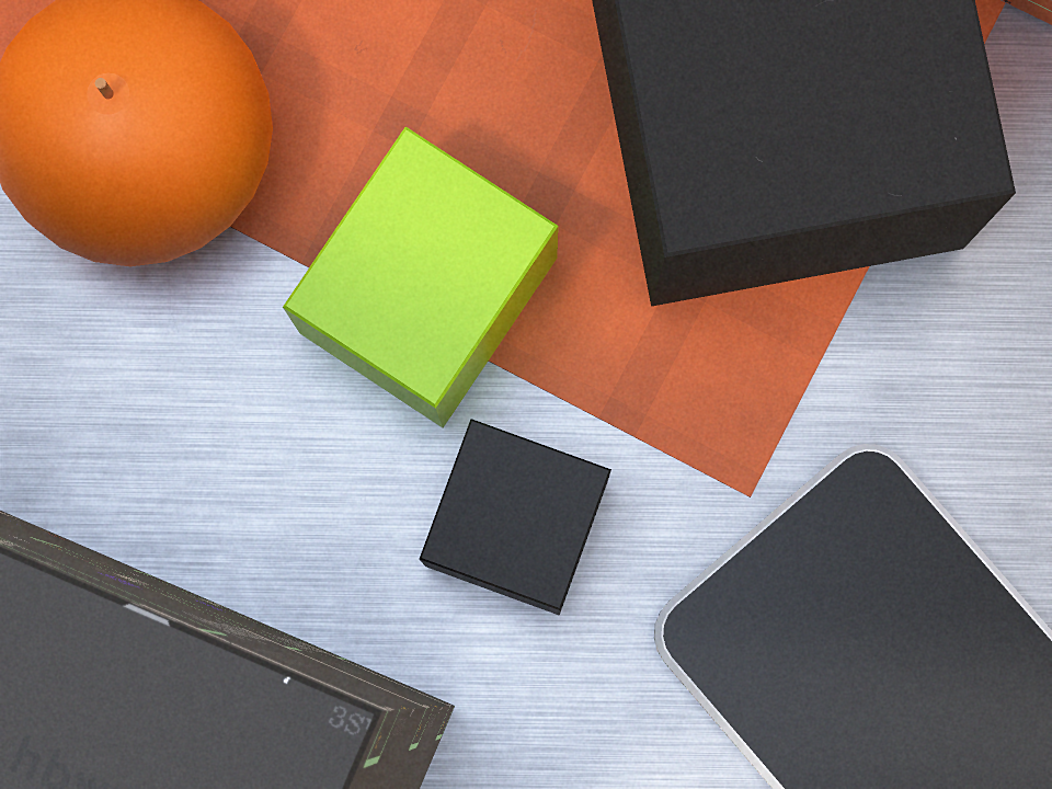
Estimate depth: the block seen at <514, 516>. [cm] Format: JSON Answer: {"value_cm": 59.5}
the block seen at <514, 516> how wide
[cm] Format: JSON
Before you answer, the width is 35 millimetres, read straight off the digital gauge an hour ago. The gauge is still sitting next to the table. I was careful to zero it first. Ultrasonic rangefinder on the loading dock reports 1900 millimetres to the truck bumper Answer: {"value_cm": 3.5}
